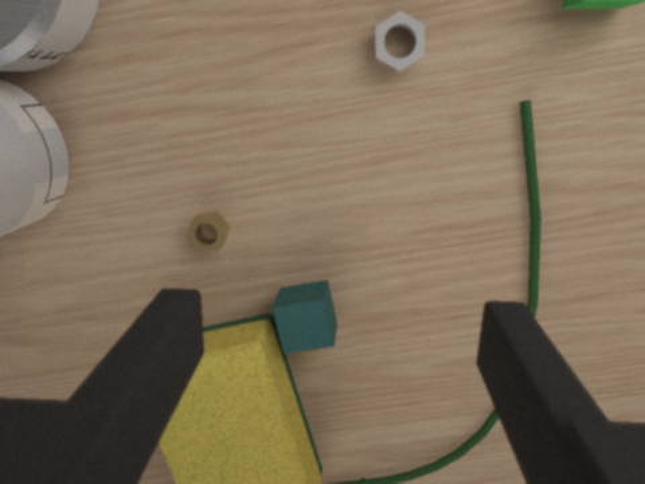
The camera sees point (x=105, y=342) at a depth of 26.8 cm.
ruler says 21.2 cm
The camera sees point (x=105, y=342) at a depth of 21.2 cm.
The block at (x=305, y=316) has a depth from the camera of 18 cm.
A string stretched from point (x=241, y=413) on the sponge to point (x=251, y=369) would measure 1.9 cm.
